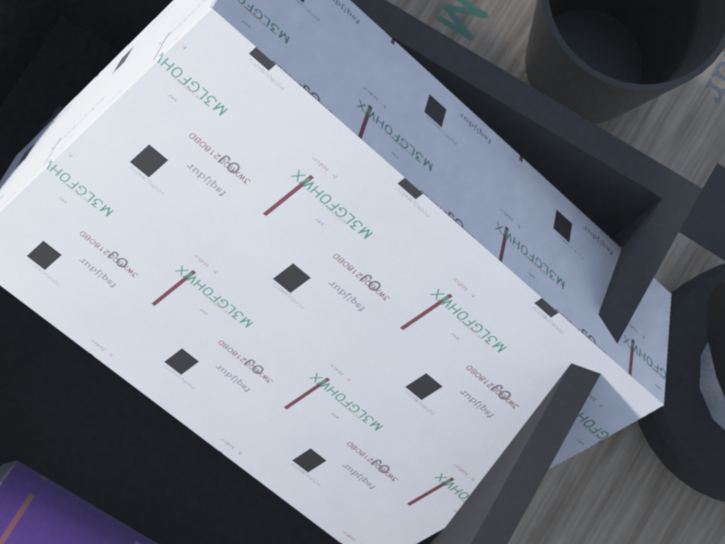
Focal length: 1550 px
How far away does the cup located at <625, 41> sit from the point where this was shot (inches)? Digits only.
31.8
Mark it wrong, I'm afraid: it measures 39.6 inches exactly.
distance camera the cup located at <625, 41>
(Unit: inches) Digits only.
39.6
